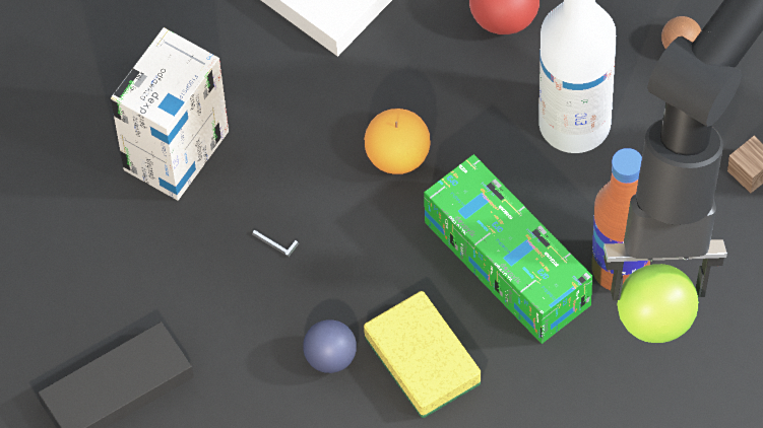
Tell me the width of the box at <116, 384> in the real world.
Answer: ~0.07 m
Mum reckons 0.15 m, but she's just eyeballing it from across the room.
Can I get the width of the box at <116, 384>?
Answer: ~0.07 m
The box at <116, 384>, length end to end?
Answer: ~0.15 m
